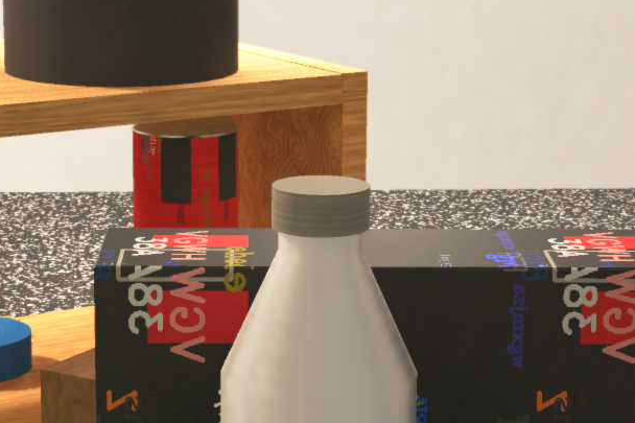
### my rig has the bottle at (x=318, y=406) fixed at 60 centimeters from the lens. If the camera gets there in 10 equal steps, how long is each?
6 centimeters

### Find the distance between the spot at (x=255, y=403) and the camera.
About 60.7 centimeters

